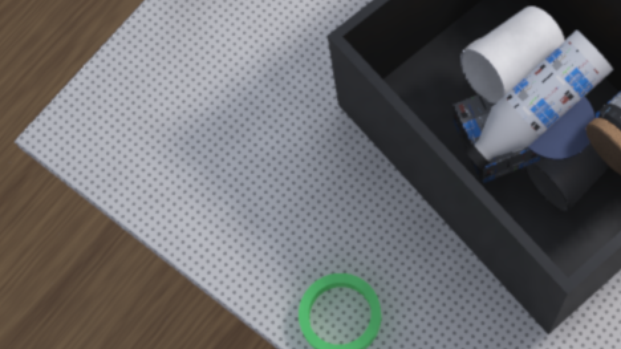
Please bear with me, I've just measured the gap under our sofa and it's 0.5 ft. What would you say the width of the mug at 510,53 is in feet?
0.2
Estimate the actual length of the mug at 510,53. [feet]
0.4
